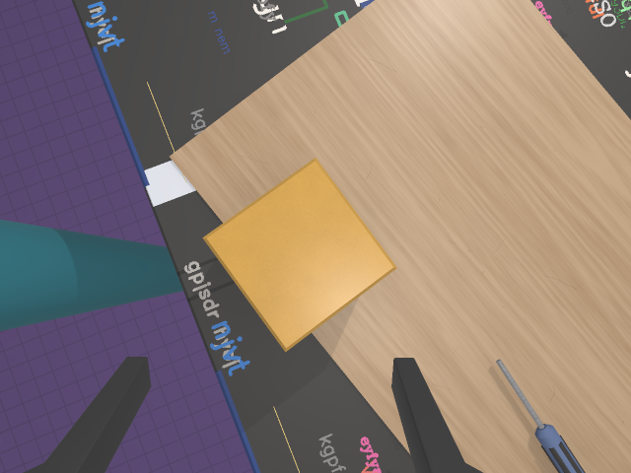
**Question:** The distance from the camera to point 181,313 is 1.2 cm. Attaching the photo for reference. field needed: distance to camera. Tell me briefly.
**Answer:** I think there's been a mix-up: it looks like 1.173 meters, not 1.2 cm.

